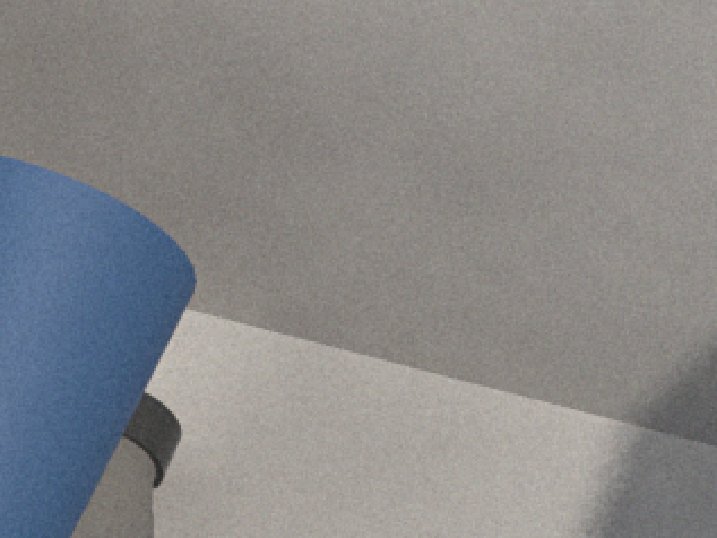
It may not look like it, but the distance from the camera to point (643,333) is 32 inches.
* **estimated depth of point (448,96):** 30.3 inches
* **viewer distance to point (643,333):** 32 inches
